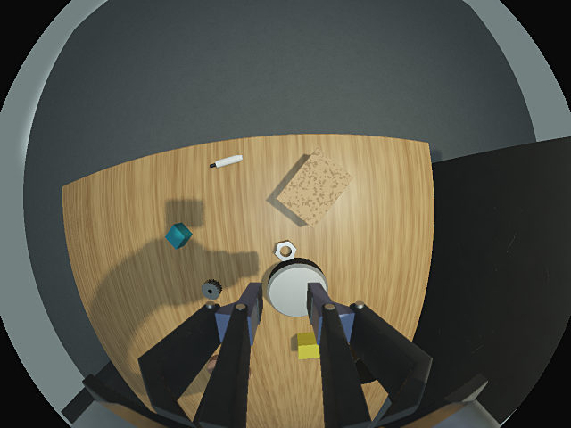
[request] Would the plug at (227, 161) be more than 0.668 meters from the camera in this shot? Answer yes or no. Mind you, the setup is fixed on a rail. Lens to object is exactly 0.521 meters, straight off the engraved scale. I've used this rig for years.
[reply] no
